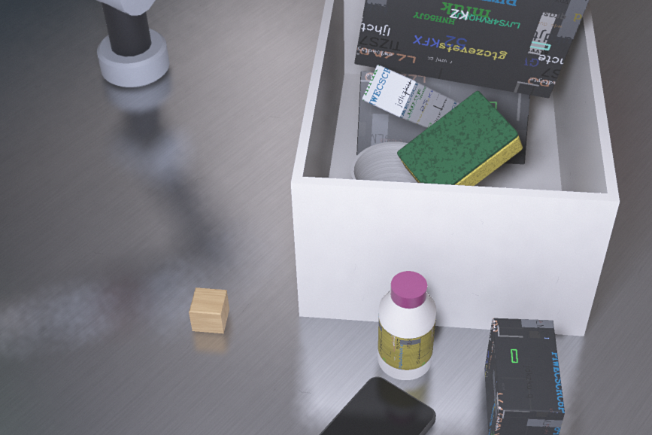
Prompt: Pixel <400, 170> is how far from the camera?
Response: 38.4 inches.

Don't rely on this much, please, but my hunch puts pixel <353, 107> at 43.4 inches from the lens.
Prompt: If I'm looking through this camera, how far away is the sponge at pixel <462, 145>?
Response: 34.7 inches.

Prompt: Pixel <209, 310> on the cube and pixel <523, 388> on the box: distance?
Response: 11.4 inches.

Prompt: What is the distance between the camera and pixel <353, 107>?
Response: 44.4 inches.

